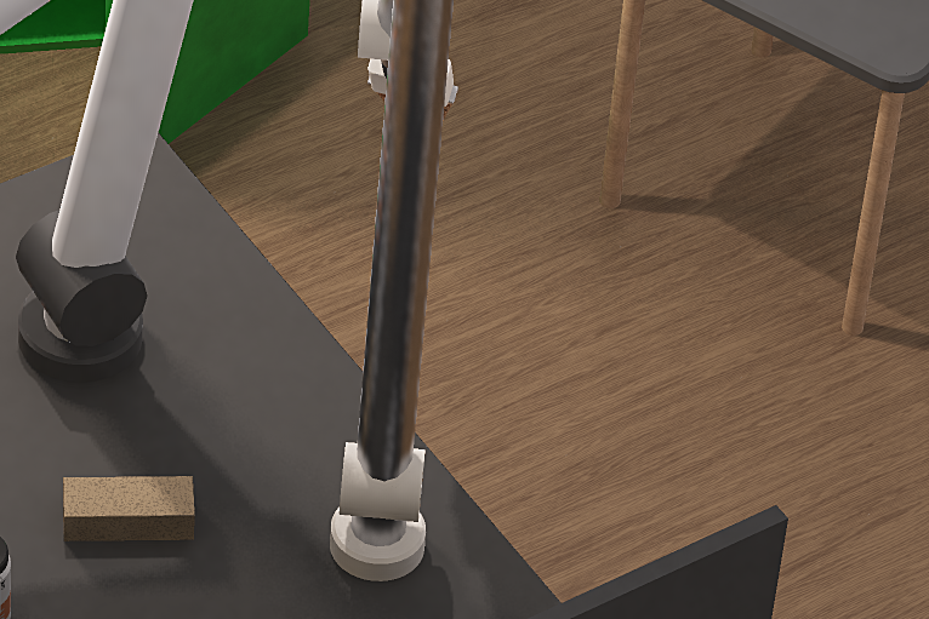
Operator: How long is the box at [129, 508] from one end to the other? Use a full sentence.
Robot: Along its longest axis, the box at [129, 508] measures 0.14 meters.
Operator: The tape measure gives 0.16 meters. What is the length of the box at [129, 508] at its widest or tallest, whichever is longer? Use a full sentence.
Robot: The span of the box at [129, 508] along its longest direction is 0.16 meters.
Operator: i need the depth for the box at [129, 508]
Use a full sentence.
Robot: Seen from the camera, the box at [129, 508] lies at a depth of 6.16 meters.
